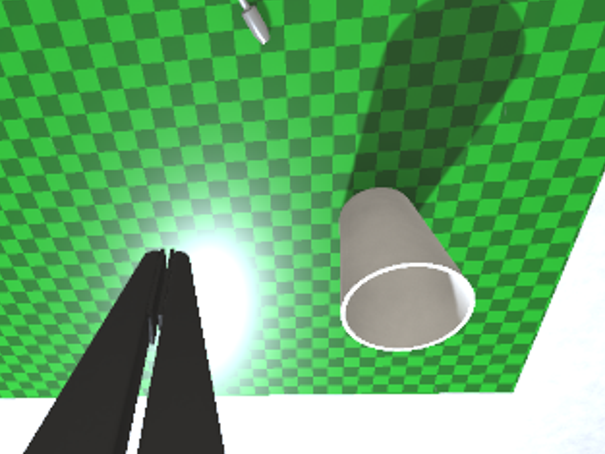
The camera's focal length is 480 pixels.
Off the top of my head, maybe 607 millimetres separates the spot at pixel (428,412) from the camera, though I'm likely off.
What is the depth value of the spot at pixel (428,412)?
About 1856 millimetres
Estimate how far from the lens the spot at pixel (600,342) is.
About 1644 millimetres
